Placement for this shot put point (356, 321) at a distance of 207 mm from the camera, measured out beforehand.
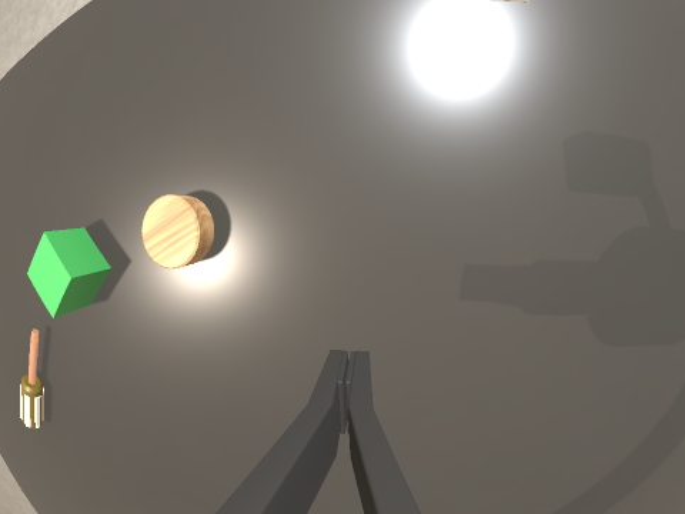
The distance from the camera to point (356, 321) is 207 mm.
